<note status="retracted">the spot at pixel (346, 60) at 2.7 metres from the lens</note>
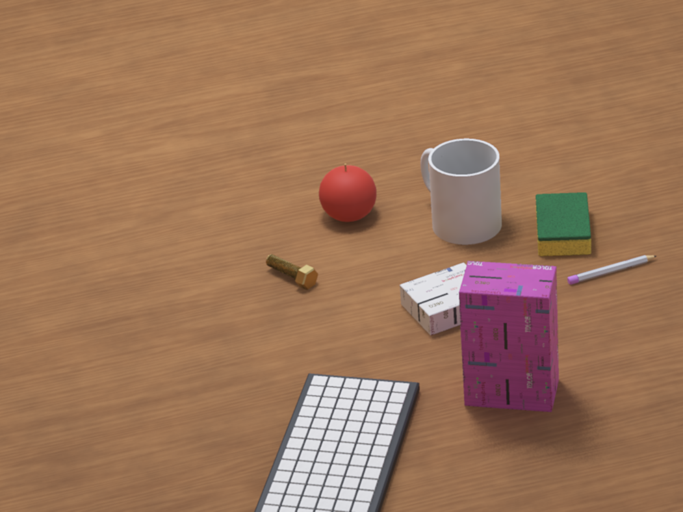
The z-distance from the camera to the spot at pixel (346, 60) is 3.3 metres.
